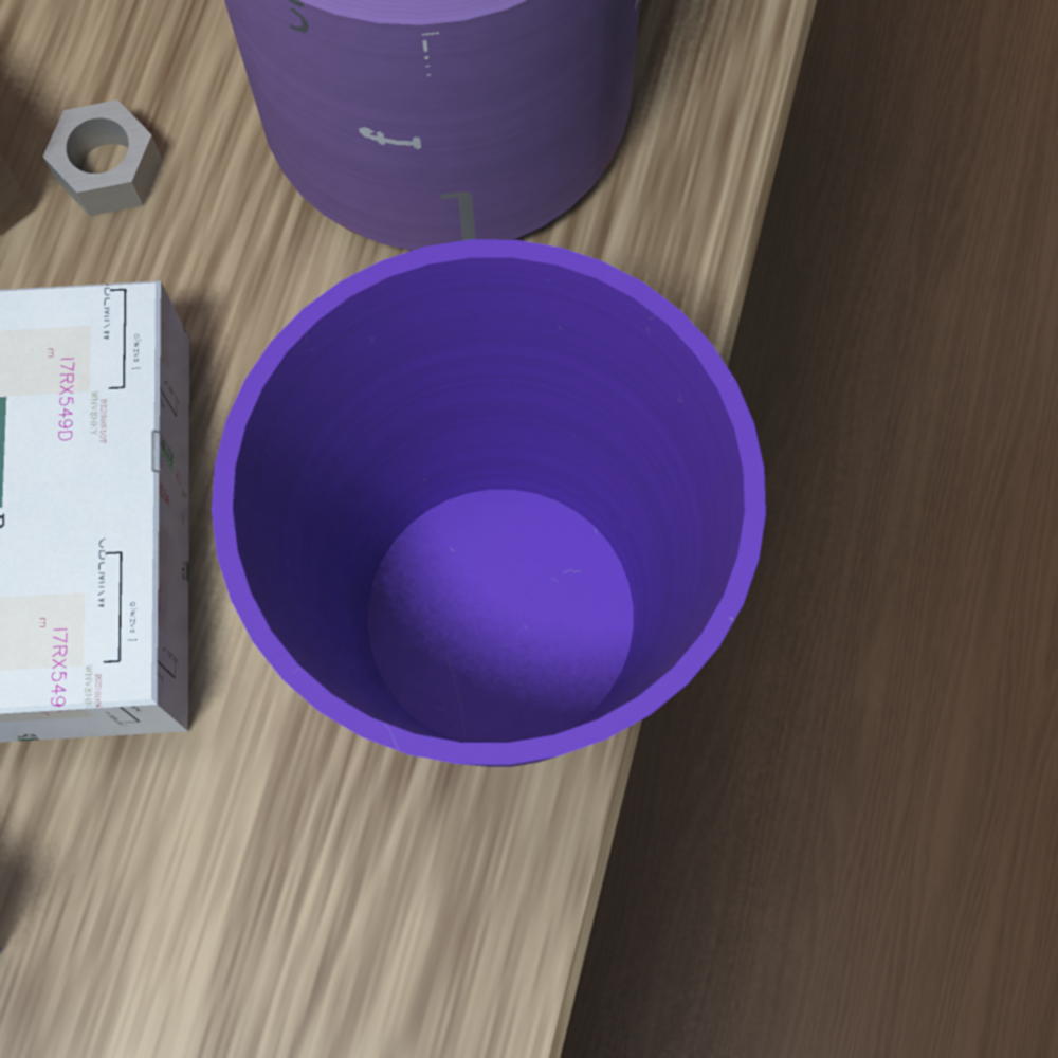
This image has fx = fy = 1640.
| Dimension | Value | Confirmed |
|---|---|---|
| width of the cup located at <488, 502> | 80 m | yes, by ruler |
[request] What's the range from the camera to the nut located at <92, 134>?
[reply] 339 millimetres
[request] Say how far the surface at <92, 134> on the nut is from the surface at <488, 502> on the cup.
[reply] 115 millimetres
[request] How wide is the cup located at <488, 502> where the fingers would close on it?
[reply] I think there's been a mix-up: it looks like 80 millimetres, not 80 m.
